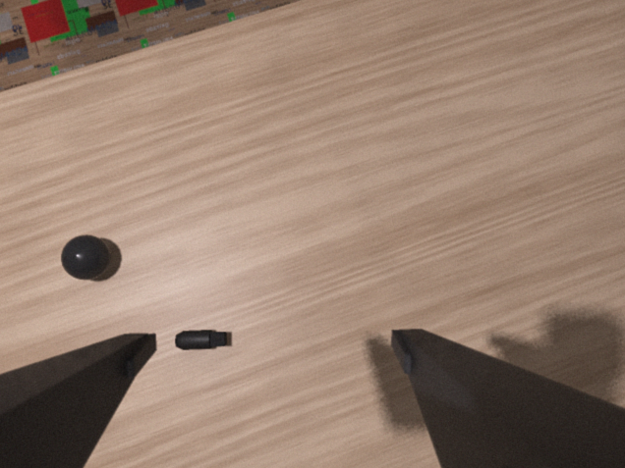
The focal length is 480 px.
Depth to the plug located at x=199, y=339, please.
About 413 mm
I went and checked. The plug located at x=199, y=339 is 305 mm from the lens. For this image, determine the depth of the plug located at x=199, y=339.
305 mm
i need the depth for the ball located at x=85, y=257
About 297 mm
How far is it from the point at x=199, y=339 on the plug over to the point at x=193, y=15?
About 964 mm
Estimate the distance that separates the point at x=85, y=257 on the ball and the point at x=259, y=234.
About 110 mm
